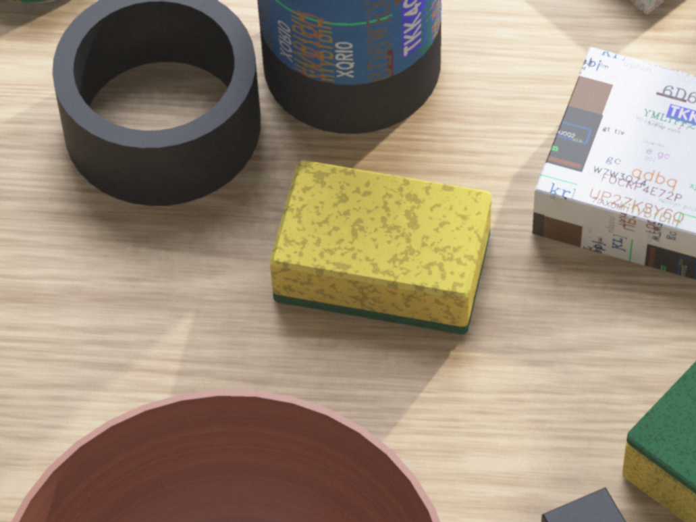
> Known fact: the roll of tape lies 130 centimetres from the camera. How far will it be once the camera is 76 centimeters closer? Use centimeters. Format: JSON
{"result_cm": 54}
